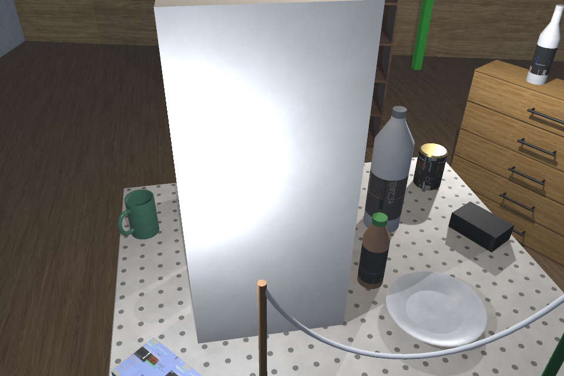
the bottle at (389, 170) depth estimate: 1104 millimetres.
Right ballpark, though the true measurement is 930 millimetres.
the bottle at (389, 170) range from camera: 930 millimetres.
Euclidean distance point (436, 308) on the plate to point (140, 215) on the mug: 569 millimetres.
